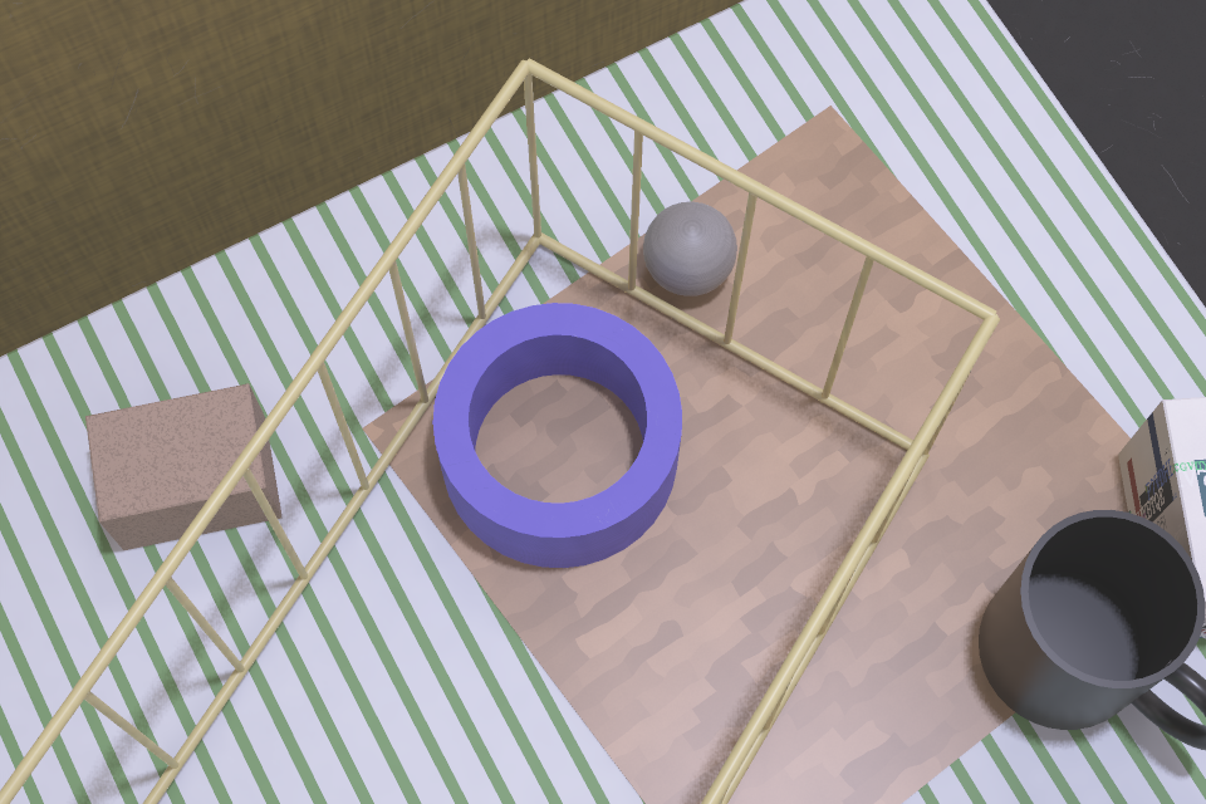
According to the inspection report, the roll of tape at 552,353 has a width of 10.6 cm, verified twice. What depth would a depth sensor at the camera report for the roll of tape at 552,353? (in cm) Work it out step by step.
True size ~ 10.6 cm (given)
Edges: (435, 435), (680, 435)
Apparent size = 680 - 435 = 245 px
Focal length ~ 1890 px
Depth = focal length * true size / apparent size = 1890 * 10.6 / 245 = 81.8 cm
